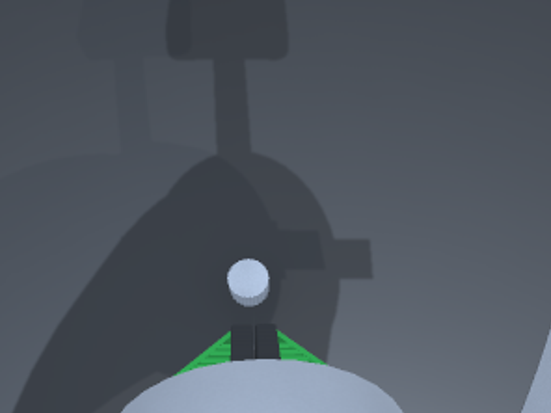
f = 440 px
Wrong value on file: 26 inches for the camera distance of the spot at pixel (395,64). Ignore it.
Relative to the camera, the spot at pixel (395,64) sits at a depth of 12.3 inches.
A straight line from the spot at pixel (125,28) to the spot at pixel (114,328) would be 10 inches long.
